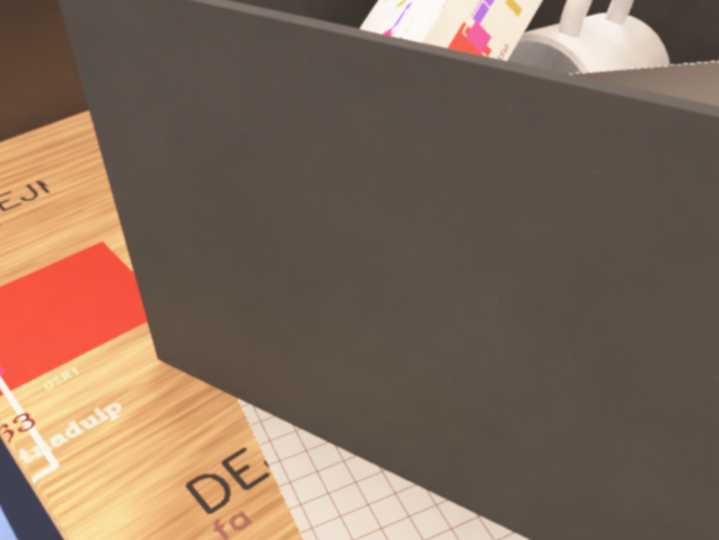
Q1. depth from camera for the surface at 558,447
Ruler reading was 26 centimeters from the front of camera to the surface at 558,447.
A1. 26 centimeters

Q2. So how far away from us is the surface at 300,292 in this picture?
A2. about 28.8 centimeters

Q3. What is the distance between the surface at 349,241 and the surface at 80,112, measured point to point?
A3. about 36.8 centimeters

